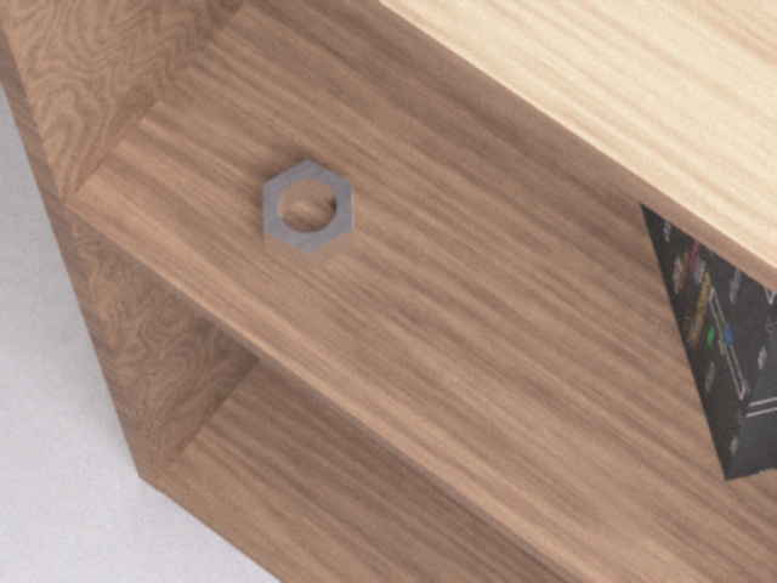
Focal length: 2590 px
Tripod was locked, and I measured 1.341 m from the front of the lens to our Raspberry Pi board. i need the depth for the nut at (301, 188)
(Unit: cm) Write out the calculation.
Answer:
Actual span ~ 2.5 cm
Endpoints: (264, 216), (352, 216)
Span in the image = 352 - 264 = 88 px
Distance from the camera = focal length * actual span / span in the image = 2590 * 2.5 / 88 = 73.6 cm
